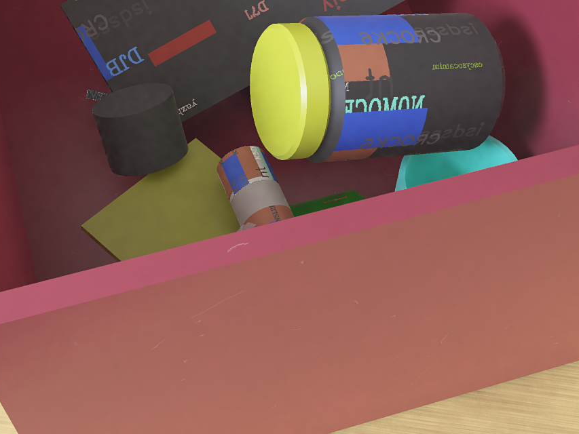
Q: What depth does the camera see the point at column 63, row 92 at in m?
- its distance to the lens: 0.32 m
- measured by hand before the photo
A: The stated value is 0.32 m.
